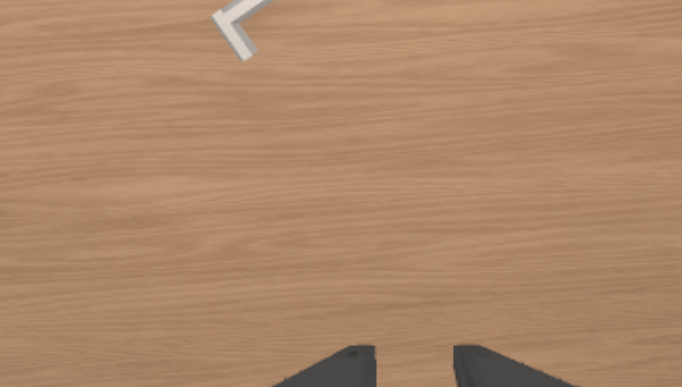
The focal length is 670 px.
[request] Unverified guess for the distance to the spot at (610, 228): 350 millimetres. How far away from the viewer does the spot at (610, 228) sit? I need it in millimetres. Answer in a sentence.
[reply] The spot at (610, 228) sits about 339 millimetres away.
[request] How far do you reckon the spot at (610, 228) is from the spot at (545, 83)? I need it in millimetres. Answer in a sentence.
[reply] I get 84 millimetres.
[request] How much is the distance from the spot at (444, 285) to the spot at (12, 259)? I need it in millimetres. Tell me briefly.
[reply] 227 millimetres
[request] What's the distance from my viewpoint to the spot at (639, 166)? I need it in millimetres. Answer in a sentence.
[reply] It's 326 millimetres away.
